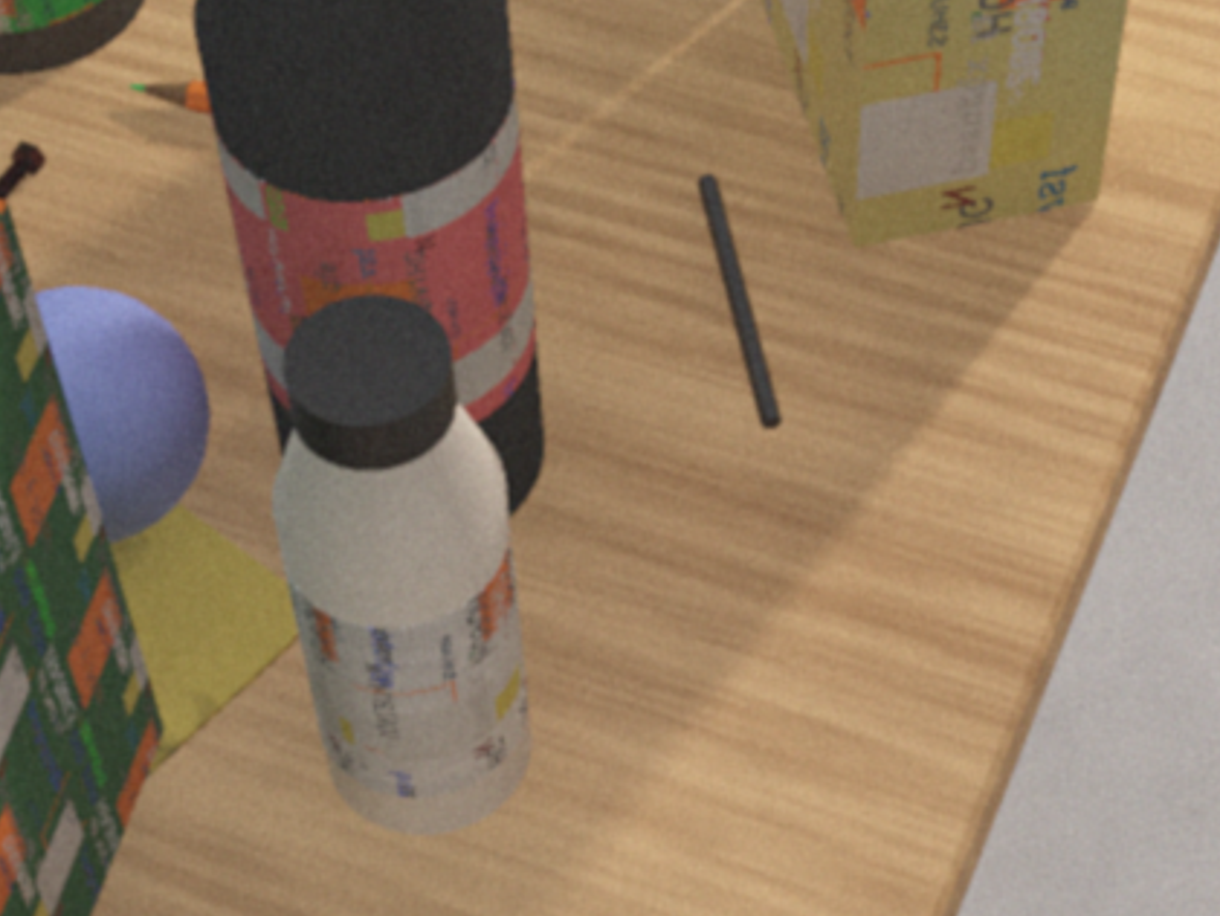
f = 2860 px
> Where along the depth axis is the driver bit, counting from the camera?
669 millimeters, roughly.
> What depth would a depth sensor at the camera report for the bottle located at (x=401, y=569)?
Roughly 519 millimeters from the viewpoint.
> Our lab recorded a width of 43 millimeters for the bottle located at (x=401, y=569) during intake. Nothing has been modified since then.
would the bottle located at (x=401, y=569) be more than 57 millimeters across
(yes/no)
No
